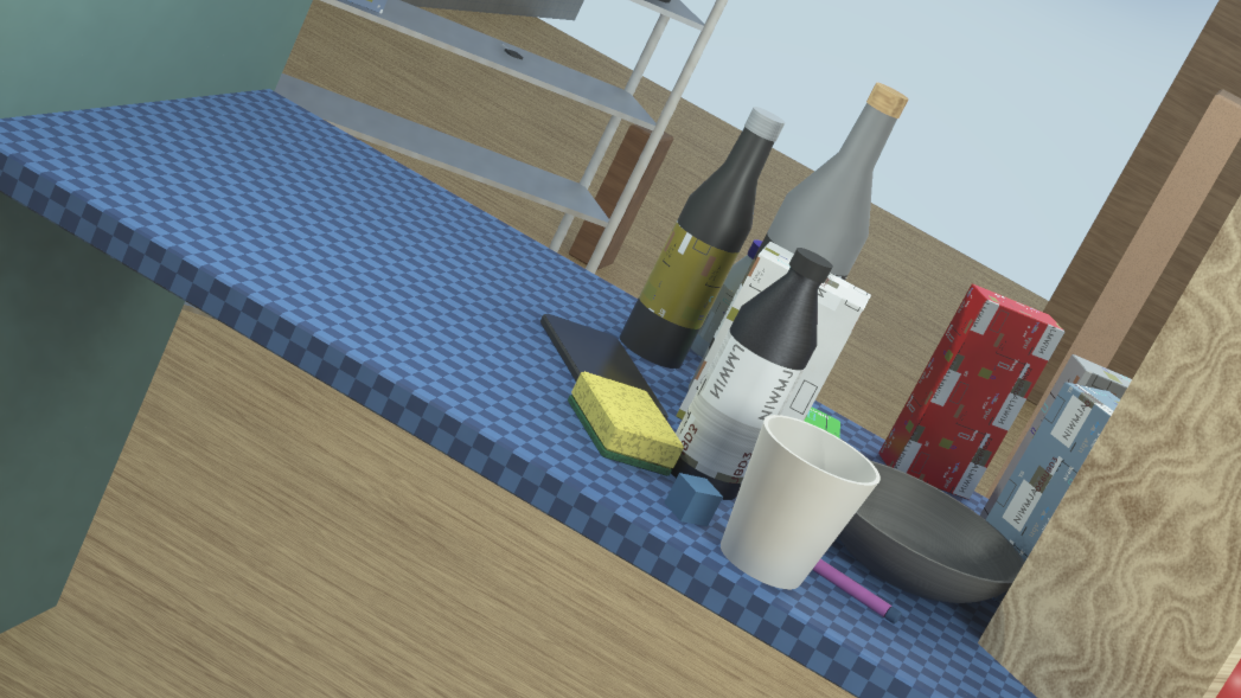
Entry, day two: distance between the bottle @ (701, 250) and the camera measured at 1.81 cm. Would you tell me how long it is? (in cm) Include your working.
1.81 cm can't be right, so I'll go by the picture.
Distance ≈ 181.4 cm
Edges: (646, 359), (770, 112)
Size in the image = sqrt((770 - 646)^2 + (359 - 112)^2) = 276 px
Focal length ≈ 2150 px
True size = distance * size in the image / focal length = 181.4 * 276 / 2150 = 23.3 cm
